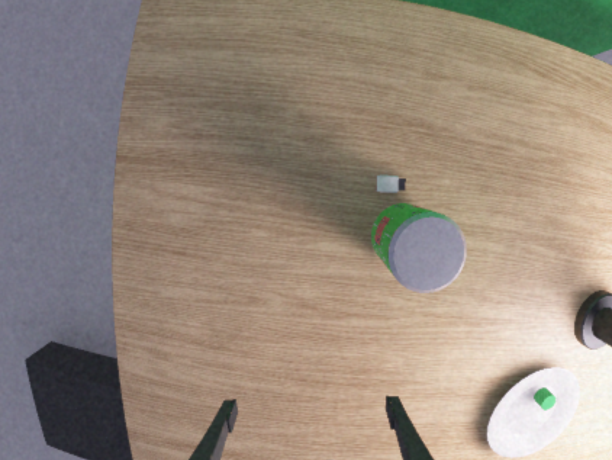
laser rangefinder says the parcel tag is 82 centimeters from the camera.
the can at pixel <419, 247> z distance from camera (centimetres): 31.9
